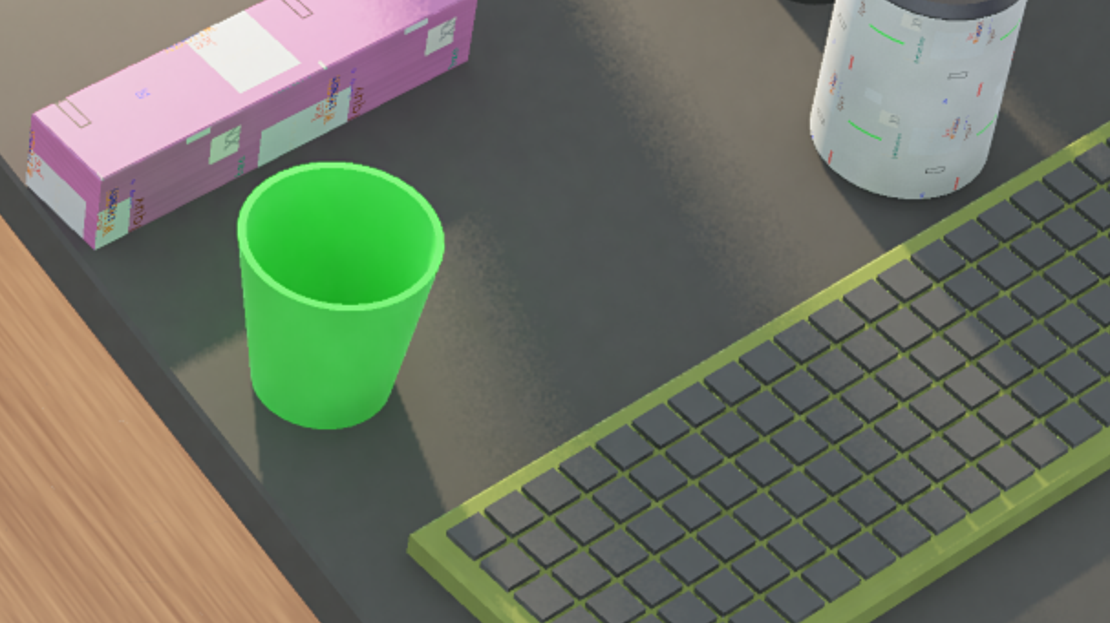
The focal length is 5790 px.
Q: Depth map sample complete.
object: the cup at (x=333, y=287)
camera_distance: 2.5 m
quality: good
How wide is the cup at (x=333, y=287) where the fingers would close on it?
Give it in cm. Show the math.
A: Depth ~ 250.0 cm (from the question)
Endpoints: (244, 295), (426, 295)
Size in pixels = 426 - 244 = 182 px
Real size = depth * size in pixels / focal length = 250.0 * 182 / 5790 = 7.9 cm
